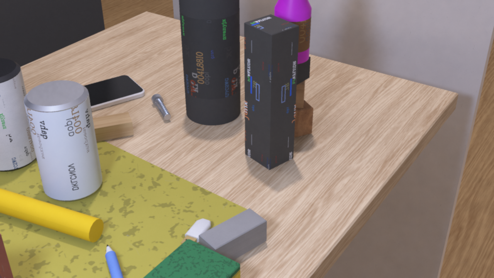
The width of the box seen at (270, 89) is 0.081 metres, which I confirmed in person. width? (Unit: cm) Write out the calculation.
True size ≈ 8.1 cm (from the question)
There's nothing to calculate: the width is 8.1 cm.
